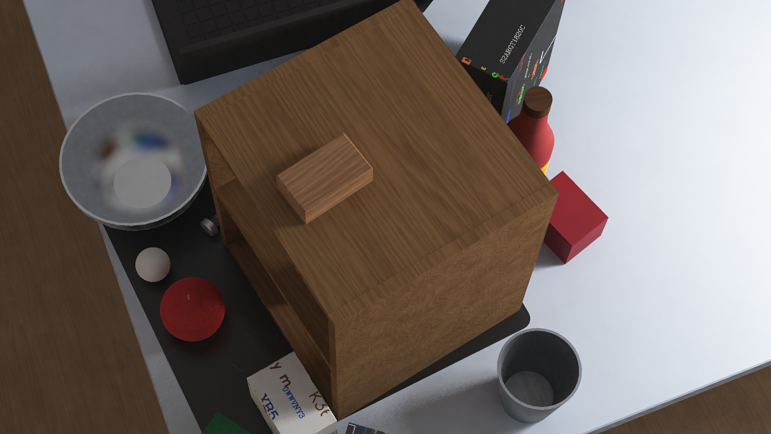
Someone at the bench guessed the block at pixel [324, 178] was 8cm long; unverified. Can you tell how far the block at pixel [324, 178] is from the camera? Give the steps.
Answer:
True size ≈ 8.1 cm
Edges: (288, 202), (360, 154)
Apparent size = sqrt((360 - 288)^2 + (202 - 154)^2) = 87 px
Focal length ≈ 1330 px
Depth = focal length * true size / apparent size = 1330 * 8.1 / 87 = 123.8 cm
